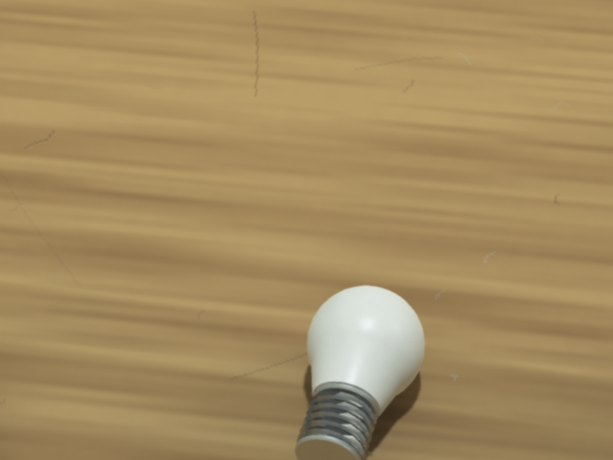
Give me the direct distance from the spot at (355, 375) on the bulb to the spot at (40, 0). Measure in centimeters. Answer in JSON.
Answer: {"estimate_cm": 14.5}
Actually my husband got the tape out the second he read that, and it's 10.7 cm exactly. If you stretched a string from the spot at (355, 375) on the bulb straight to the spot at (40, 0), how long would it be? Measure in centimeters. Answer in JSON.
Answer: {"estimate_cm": 10.7}
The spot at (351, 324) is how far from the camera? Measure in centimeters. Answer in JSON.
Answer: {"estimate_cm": 43.2}
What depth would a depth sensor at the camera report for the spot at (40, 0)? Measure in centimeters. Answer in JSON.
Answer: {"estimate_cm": 50.1}
